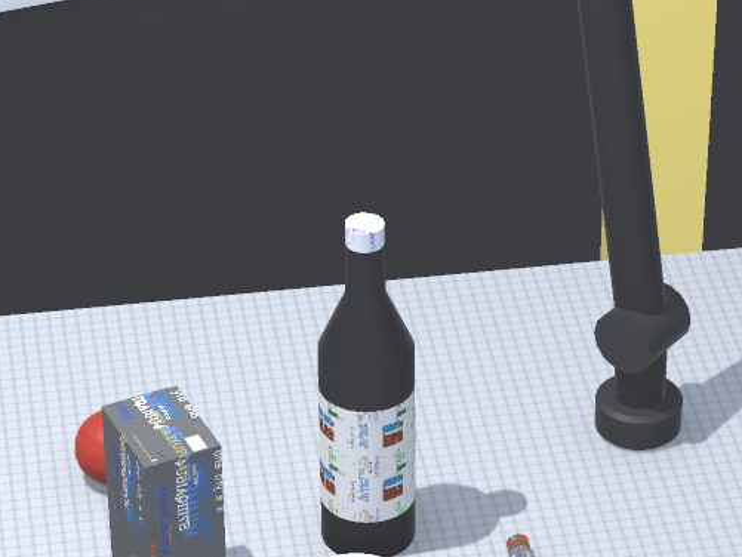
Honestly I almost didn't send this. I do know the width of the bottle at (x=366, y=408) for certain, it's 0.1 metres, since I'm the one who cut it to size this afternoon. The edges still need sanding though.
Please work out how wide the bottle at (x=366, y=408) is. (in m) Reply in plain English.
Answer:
The bottle at (x=366, y=408) measures 0.1 metres across.
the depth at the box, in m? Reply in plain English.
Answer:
The distance from the camera to the box is 3.39 metres.
